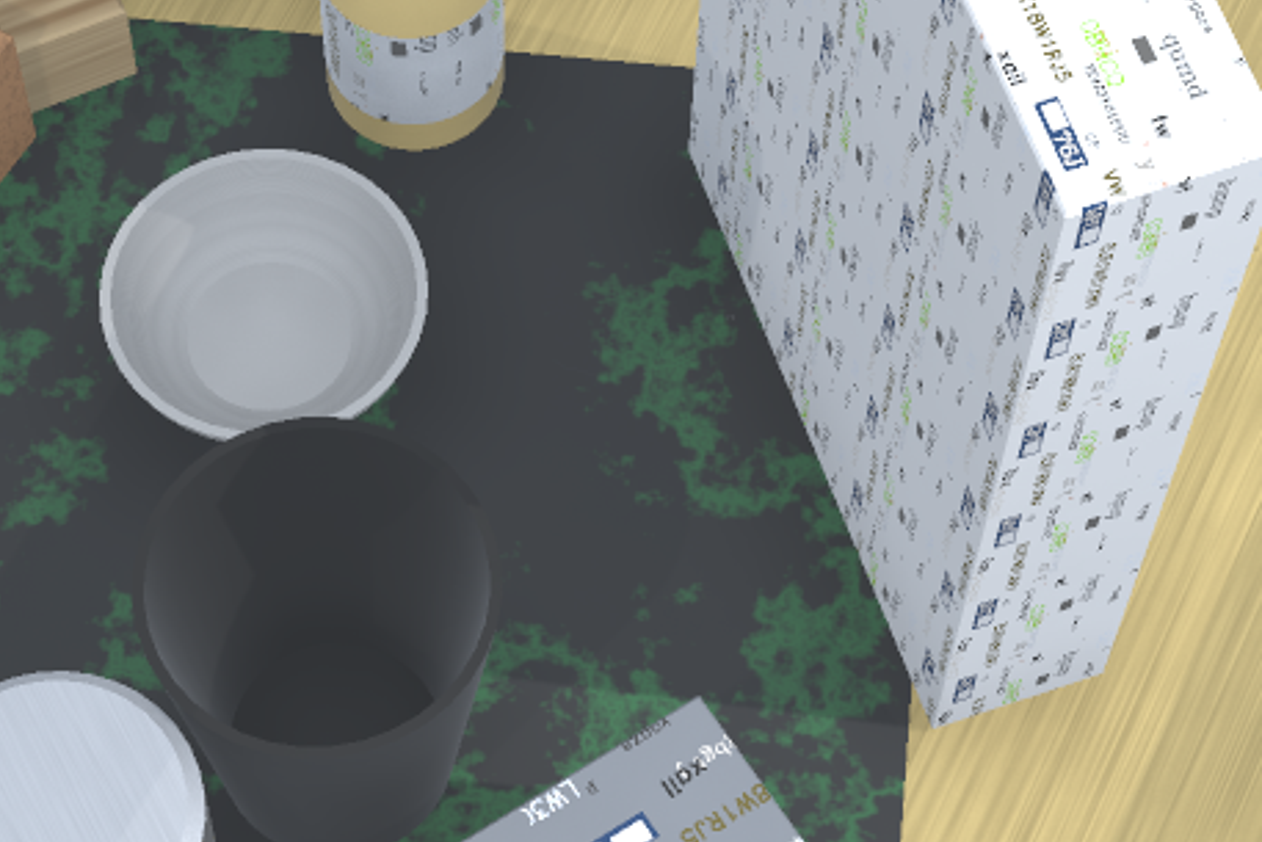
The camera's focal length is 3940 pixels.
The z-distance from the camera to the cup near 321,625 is 106.4 cm.
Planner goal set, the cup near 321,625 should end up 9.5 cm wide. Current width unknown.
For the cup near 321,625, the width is 8.9 cm.
